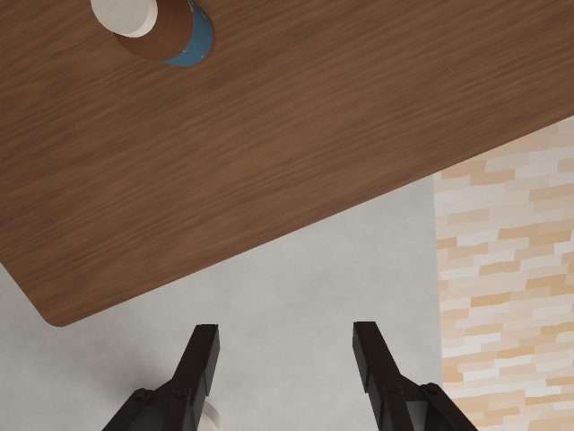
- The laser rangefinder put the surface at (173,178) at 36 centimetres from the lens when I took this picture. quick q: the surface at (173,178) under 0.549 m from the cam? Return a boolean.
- true
